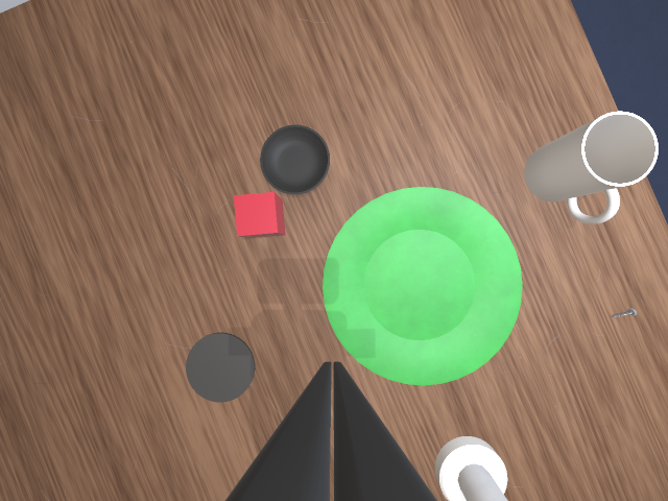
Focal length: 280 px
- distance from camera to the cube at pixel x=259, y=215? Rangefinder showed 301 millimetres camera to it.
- 301 millimetres.
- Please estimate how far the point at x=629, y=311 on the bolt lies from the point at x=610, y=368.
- Approx. 73 millimetres.
